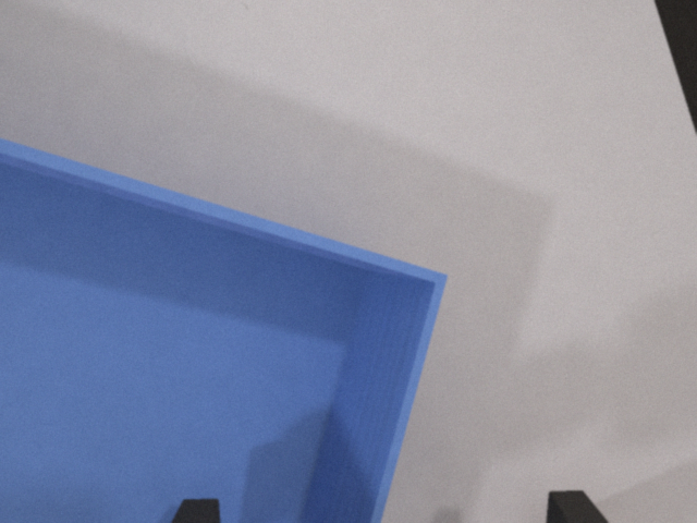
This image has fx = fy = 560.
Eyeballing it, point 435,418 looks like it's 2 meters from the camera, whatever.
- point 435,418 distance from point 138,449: 0.079 meters
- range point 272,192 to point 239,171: 0.01 meters
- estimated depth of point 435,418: 0.159 meters
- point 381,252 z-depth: 0.151 meters
